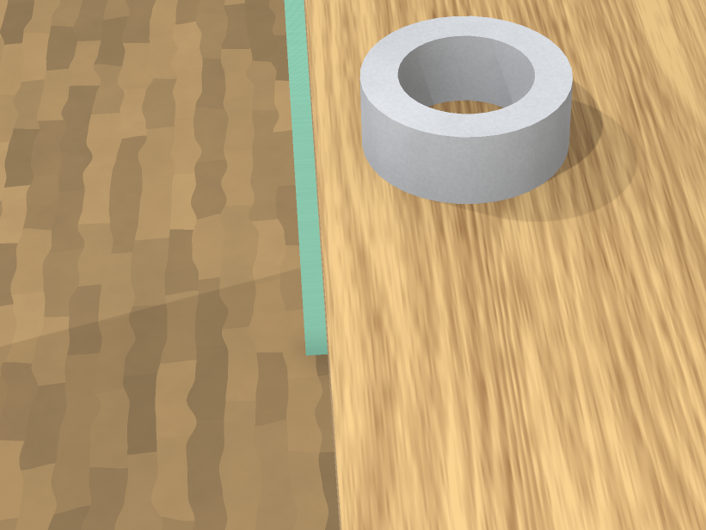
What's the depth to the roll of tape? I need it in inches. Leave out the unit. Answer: 15.3
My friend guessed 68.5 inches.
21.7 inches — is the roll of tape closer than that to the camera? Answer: yes
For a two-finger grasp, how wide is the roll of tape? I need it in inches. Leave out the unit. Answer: 1.9
